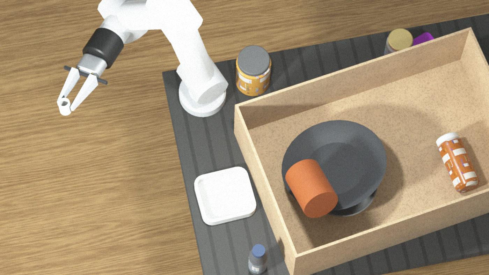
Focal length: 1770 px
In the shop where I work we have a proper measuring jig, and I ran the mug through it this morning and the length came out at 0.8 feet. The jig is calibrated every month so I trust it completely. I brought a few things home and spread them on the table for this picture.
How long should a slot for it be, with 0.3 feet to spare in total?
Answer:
1.1 feet.
